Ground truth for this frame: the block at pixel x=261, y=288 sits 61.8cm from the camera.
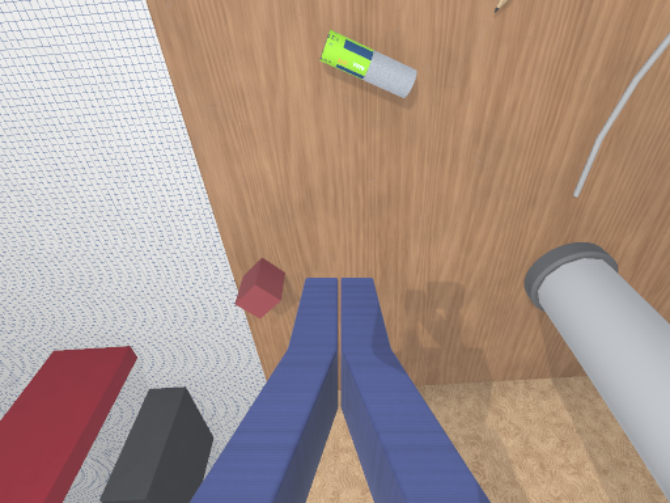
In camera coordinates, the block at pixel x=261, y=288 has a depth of 61.8cm.
